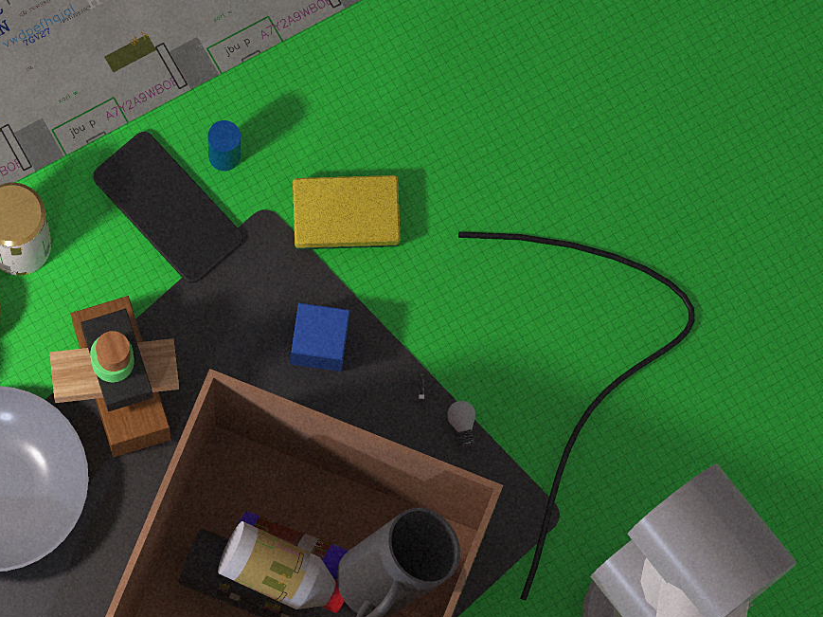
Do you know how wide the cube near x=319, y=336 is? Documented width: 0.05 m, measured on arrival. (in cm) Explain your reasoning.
Real span = 5.0 cm (your figure)
So the width is 5.0 cm.
